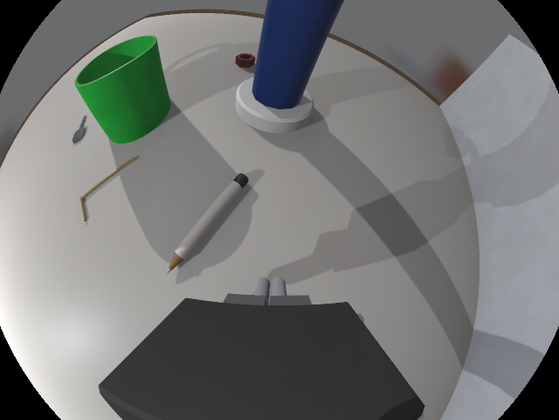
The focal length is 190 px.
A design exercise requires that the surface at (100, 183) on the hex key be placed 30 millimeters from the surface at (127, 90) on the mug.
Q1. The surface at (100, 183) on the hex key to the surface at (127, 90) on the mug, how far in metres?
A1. 0.094

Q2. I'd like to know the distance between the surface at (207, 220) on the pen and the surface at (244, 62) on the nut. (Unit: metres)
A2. 0.235

